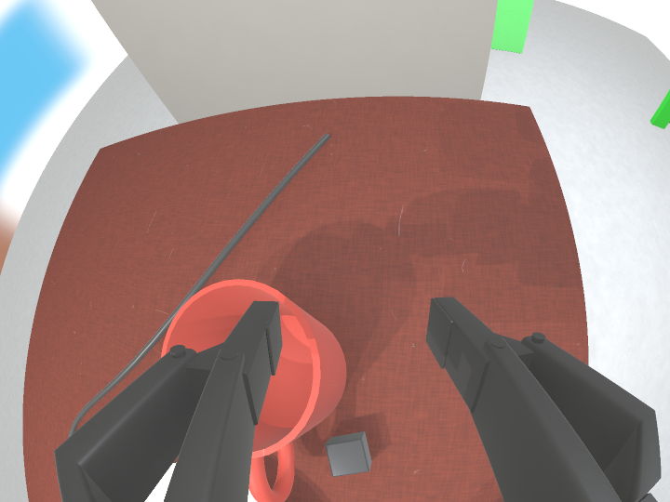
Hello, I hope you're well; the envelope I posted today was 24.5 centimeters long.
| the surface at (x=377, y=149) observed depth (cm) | 24.4 |
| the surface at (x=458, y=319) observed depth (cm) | 9 |
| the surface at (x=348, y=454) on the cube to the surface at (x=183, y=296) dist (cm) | 17.6 |
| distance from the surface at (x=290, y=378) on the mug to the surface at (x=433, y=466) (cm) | 11 |
